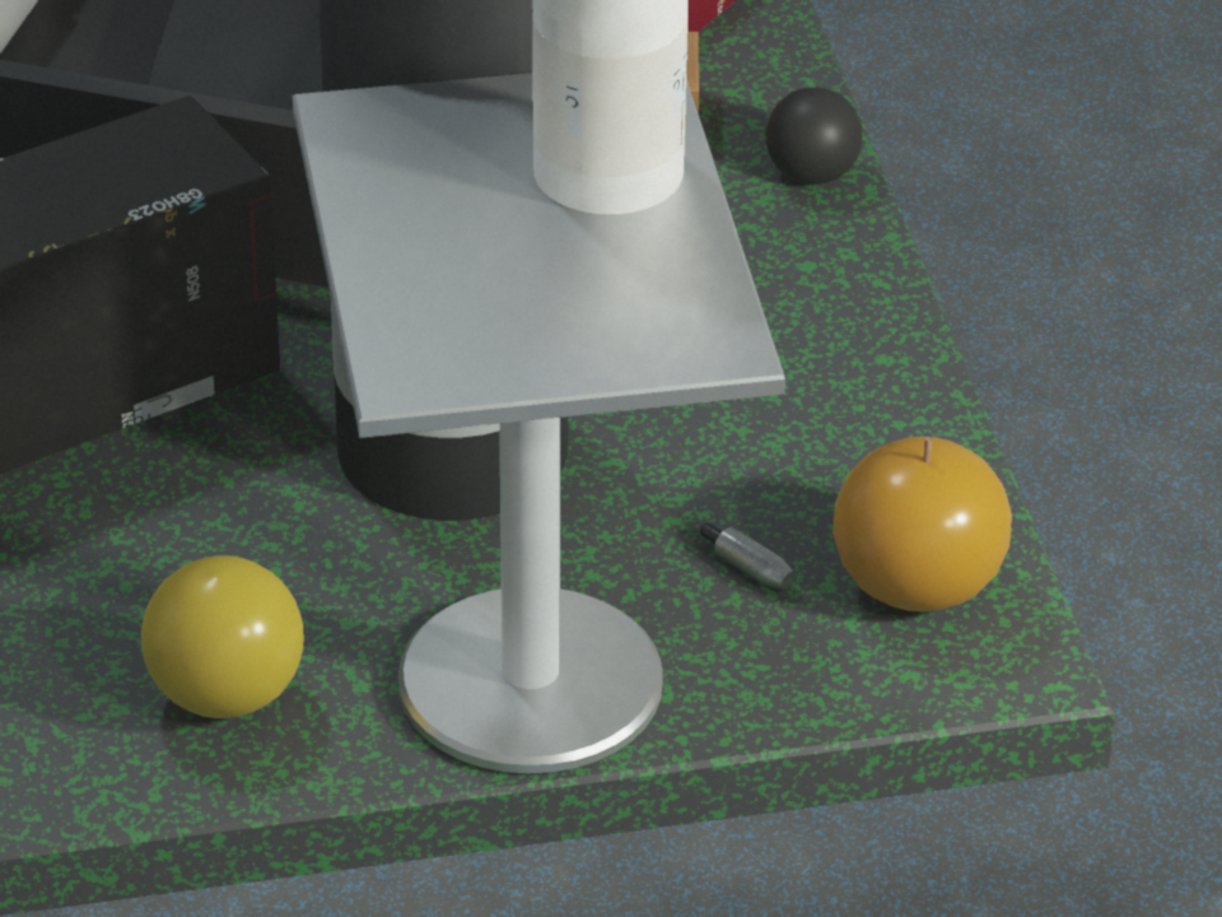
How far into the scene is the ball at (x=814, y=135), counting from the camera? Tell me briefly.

The z-distance from the camera to the ball at (x=814, y=135) is 5.8 ft.

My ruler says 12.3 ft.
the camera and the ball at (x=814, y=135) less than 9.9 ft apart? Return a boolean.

false

